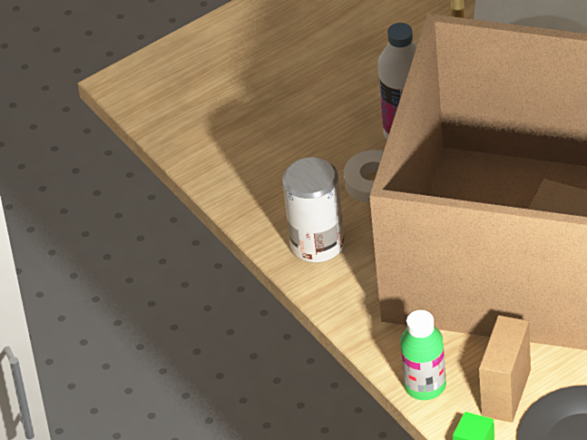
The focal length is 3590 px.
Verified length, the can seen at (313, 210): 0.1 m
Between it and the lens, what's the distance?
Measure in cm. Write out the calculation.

Real size ≈ 10.0 cm (your figure)
Edge pixels: (308, 158), (319, 261)
Apparent size = √((319 − 308)² + (261 − 158)²) = 104 px
Distance from the camera = focal length × real size ÷ apparent size = 3590 × 10.0 ÷ 104 = 345.2 cm
